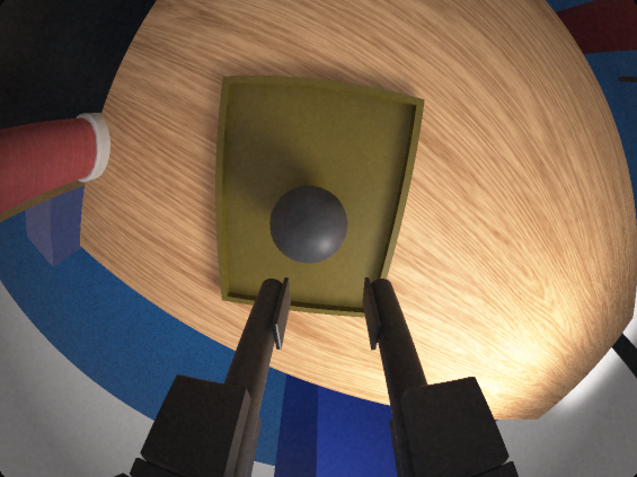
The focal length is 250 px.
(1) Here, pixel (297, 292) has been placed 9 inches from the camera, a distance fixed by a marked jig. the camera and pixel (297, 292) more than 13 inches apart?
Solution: no
